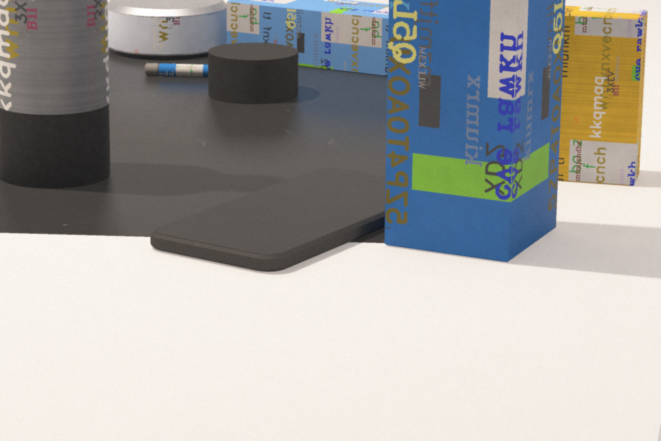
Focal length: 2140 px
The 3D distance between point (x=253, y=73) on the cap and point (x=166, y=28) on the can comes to 14.5 centimetres.
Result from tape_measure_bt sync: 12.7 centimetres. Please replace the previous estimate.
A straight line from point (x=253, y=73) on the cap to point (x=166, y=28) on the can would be 12.7 centimetres long.
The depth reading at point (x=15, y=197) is 97.2 centimetres.
